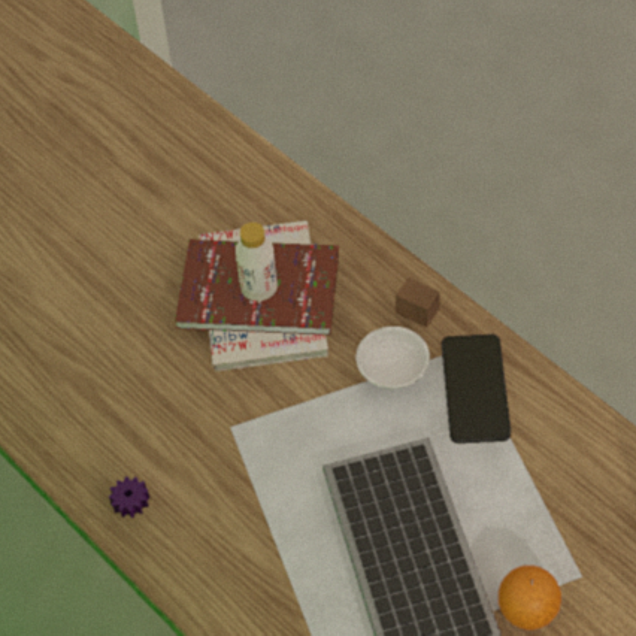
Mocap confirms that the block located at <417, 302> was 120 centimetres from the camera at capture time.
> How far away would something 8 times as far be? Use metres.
9.6
